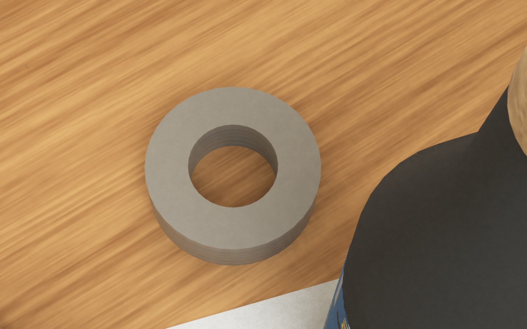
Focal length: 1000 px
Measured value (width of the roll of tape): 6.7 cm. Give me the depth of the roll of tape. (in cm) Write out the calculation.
Actual size = 6.7 cm (as stated)
Opposite edges: (145, 176), (320, 176)
Size in the image = 320 - 145 = 175 px
Distance from the camera = focal length · actual size / size in the image = 1000 · 6.7 / 175 = 38.3 cm
